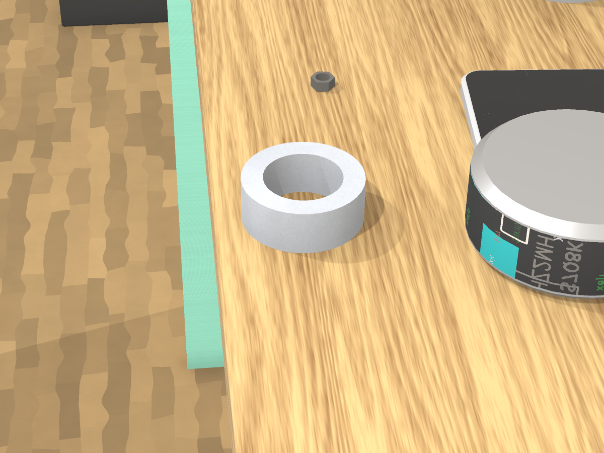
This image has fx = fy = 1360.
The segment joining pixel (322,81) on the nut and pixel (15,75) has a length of 1.896 m.
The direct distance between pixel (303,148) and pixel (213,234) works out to 0.053 m.
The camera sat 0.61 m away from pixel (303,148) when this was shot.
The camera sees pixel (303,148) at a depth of 0.61 m.
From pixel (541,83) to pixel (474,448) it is 0.245 m.
